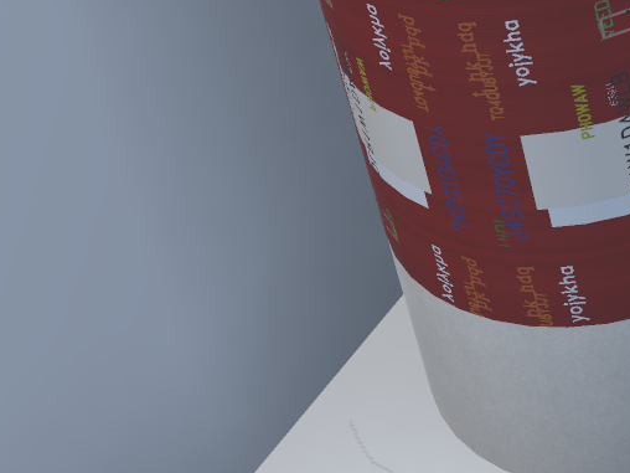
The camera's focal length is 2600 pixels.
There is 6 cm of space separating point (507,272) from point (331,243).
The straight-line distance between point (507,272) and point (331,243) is 6 cm.
